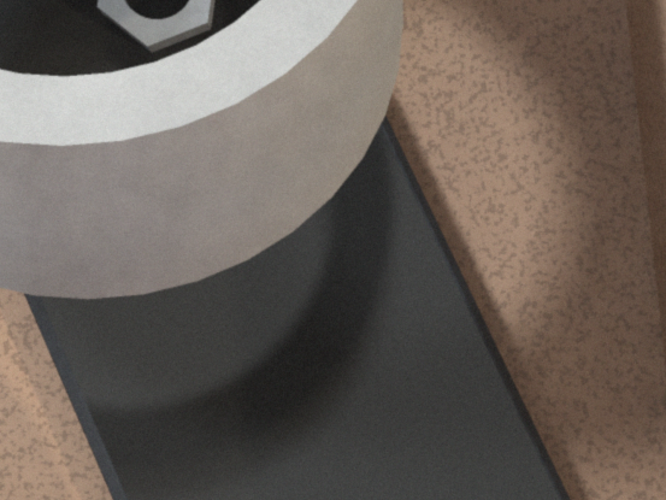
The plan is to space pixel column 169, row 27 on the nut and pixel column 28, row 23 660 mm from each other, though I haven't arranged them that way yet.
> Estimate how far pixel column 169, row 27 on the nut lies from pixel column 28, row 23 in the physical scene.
Approximately 28 mm.
